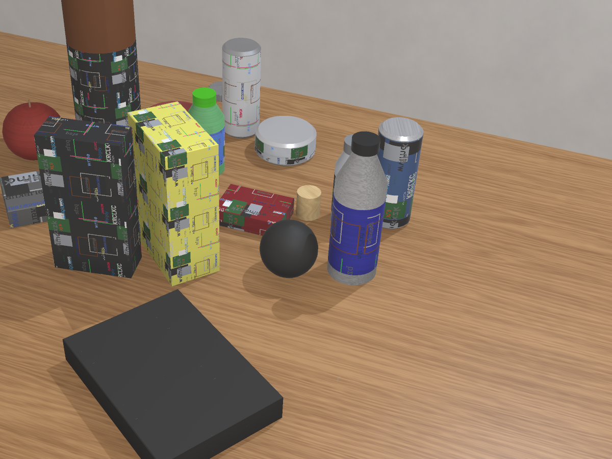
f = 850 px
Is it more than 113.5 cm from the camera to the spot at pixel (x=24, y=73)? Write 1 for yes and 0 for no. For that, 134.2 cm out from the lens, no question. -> 1
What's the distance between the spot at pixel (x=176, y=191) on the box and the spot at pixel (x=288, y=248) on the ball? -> 14 cm
